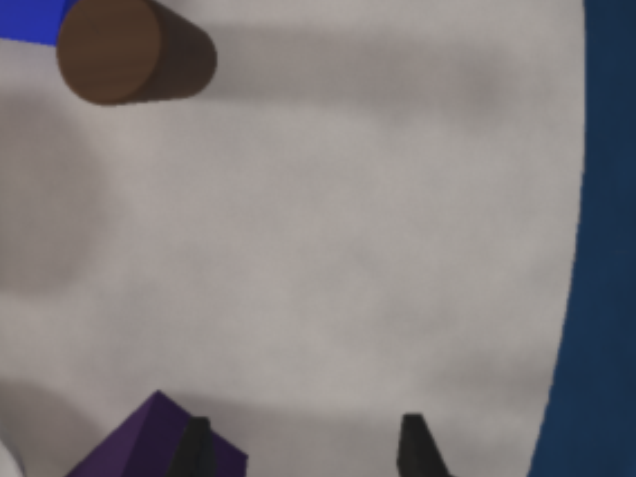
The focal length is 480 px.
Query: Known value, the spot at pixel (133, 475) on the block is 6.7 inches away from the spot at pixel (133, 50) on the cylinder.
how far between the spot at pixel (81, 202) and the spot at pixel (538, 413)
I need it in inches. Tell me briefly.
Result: 10.9 inches
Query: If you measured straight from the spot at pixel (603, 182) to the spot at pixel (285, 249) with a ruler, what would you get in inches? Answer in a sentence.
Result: I get 23.6 inches.
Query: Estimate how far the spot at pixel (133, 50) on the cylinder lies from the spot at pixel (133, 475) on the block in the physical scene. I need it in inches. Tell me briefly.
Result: Straight line: 6.7 inches.
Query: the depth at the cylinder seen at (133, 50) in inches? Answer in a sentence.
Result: The camera is 4.5 inches from the cylinder seen at (133, 50).
